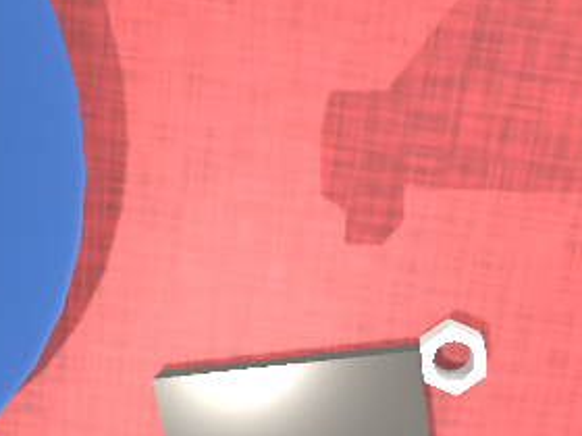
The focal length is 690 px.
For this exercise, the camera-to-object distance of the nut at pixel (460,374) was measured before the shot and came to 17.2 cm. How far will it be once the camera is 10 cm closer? 7.2 cm
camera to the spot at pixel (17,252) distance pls 17.6 cm
